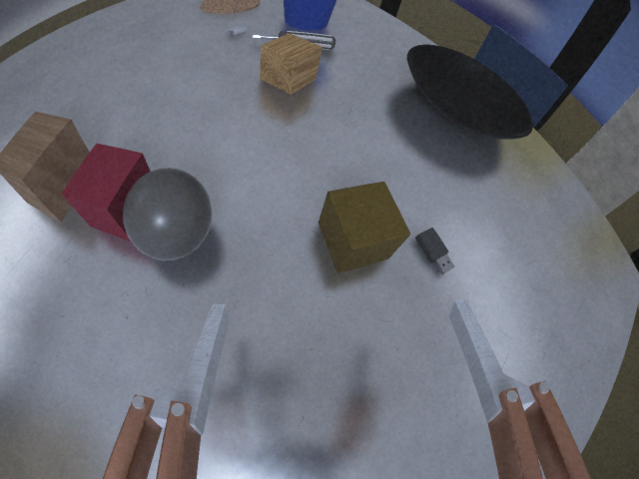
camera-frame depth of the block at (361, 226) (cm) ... 17
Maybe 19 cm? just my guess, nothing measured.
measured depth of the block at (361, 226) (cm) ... 17
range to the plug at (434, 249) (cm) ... 21
